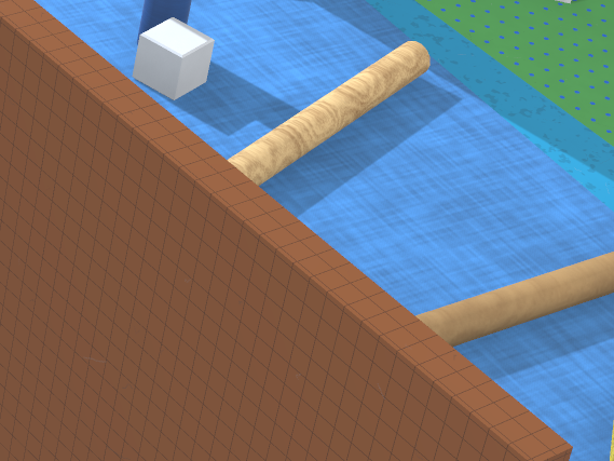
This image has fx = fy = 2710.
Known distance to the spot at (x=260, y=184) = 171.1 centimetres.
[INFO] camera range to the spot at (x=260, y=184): 171.1 centimetres
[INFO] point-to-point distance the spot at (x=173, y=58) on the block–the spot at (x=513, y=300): 29.3 centimetres
